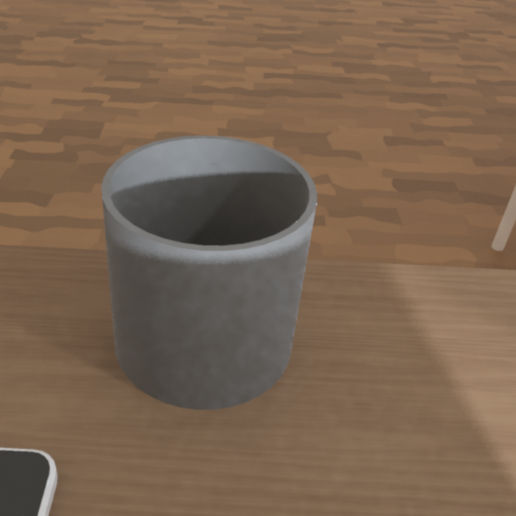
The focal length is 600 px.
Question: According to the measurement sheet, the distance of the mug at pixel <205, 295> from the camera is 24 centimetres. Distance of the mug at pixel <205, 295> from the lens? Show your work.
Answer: Depth = 24.0 cm (your figure)
So the depth is 24.0 cm.
